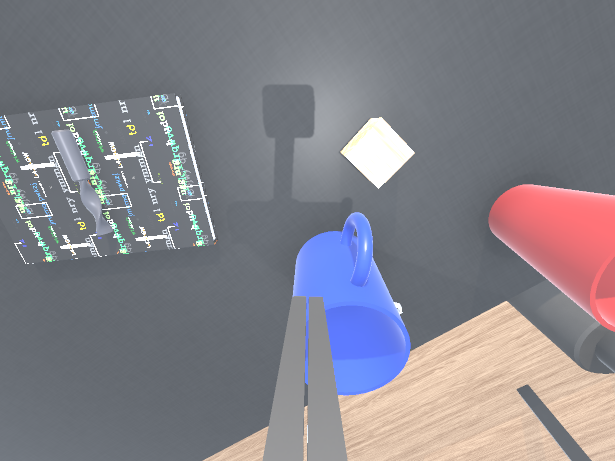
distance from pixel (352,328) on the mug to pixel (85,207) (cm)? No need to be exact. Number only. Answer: 26
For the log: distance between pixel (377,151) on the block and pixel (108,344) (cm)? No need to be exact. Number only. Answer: 37
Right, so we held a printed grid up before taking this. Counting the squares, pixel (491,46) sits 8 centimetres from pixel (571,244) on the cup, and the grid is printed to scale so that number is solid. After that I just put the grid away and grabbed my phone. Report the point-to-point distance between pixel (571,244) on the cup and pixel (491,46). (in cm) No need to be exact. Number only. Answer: 8
